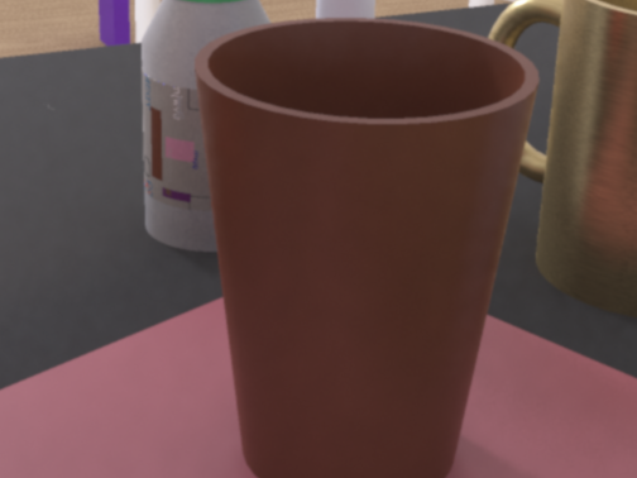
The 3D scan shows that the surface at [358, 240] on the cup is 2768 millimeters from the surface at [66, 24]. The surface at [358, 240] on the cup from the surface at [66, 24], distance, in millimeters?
2768 millimeters

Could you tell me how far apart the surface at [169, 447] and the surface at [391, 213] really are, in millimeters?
~86 millimeters

